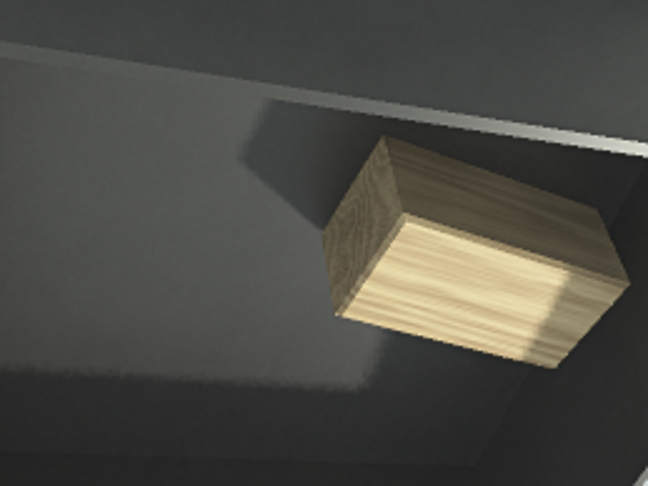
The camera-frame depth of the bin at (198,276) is 243 mm.
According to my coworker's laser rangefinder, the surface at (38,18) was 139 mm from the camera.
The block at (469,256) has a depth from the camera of 209 mm.
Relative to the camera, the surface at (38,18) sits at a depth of 139 mm.
